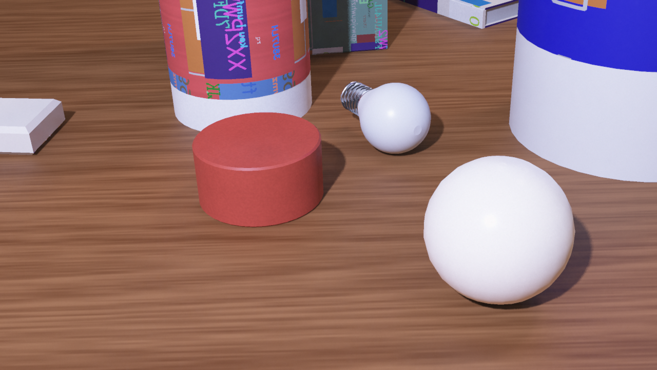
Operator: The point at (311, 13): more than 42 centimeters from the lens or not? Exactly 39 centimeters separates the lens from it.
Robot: no
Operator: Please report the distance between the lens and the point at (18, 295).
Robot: 23.7 centimeters
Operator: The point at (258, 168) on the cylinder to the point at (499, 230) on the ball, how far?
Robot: 8.4 centimeters
